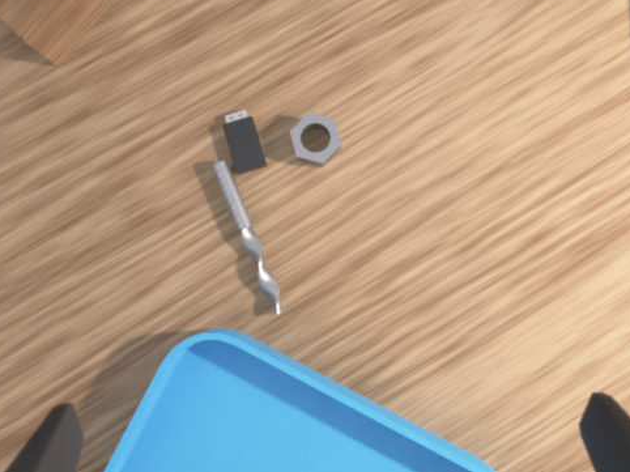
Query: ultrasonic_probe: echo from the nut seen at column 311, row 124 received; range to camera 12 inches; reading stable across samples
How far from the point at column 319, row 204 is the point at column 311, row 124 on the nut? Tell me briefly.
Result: It comes to 1.7 inches.
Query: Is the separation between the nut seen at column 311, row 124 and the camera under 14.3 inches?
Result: yes
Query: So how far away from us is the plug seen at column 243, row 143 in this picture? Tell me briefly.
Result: Depth: 12.2 inches.
